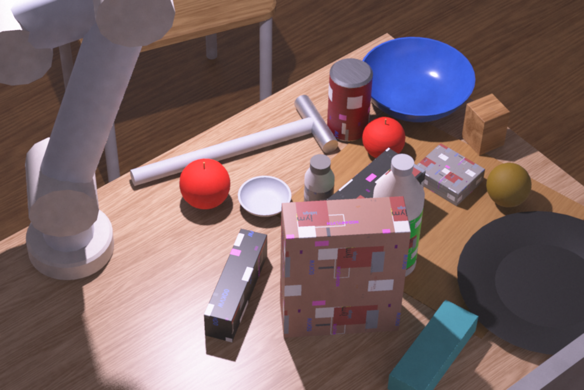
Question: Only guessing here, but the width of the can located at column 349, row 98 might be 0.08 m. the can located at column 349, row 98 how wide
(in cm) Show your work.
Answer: Depth ≈ 206.7 cm
Edges: (328, 98), (370, 101)
Apparent size = √((370 - 328)² + (101 - 98)²) = 42 px
Focal length ≈ 1350 px
Real size = depth · apparent size / focal length = 206.7 · 42 / 1350 = 6.4 cm
